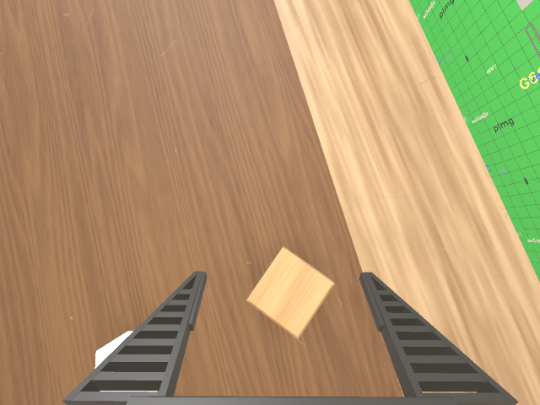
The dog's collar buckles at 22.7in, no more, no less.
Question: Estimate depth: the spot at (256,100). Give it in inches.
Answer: 7.3

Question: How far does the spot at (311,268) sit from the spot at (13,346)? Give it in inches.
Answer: 8.3

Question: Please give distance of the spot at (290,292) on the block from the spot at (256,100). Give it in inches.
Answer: 5.3

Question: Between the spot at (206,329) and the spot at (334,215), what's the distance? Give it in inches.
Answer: 4.5

